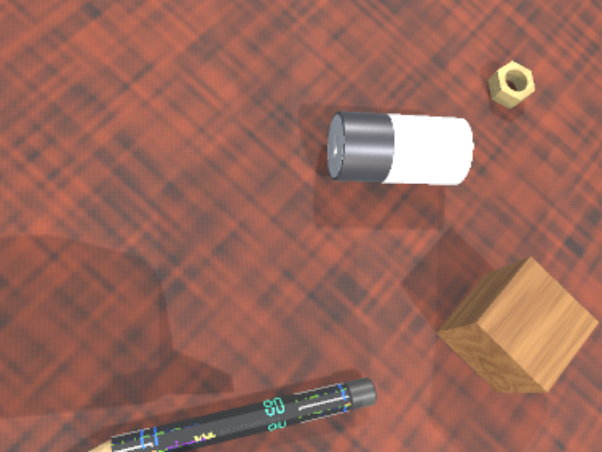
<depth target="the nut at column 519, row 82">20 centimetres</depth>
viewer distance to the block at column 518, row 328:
15.1 centimetres
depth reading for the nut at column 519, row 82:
20 centimetres
